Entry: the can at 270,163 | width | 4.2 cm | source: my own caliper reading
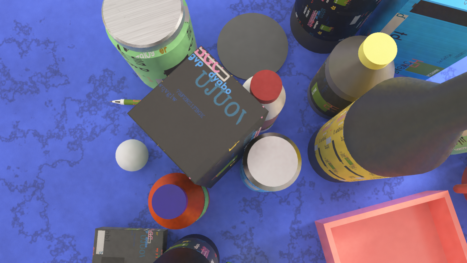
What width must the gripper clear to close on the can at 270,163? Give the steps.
Physical size = 4.2 cm, as given
No estimate is needed, so the answer is 4.2 cm.
